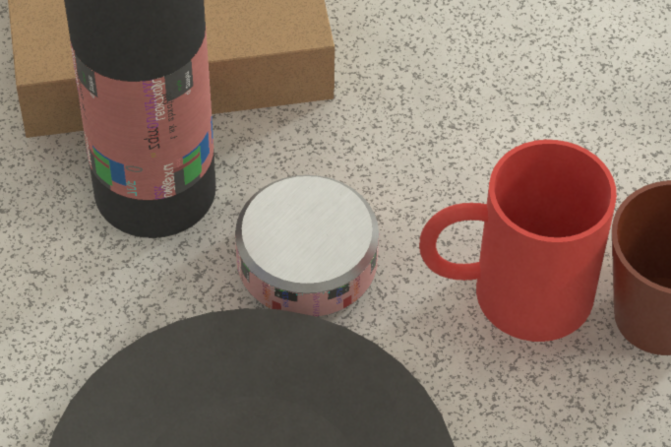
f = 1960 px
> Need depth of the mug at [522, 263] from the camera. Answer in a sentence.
The mug at [522, 263] is at a depth of 1090 mm.
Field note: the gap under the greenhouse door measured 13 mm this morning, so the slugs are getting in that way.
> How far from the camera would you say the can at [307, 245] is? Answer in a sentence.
The distance between the lens and the can at [307, 245] is 1146 mm.
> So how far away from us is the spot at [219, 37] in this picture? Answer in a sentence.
Seen from the camera, the spot at [219, 37] lies at a depth of 1214 mm.
